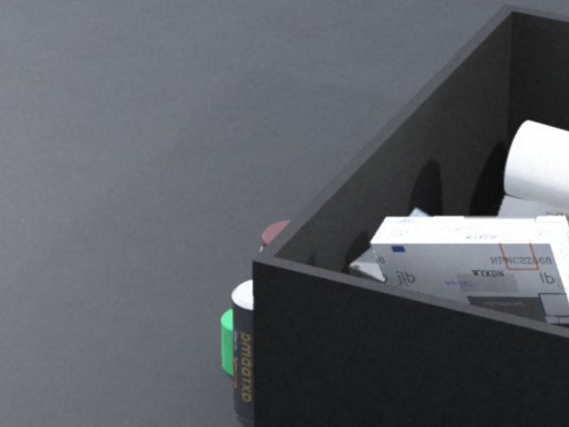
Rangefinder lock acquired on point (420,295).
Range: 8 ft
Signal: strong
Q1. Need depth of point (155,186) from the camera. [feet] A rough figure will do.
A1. 10 ft

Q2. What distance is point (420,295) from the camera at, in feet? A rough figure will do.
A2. 8 ft

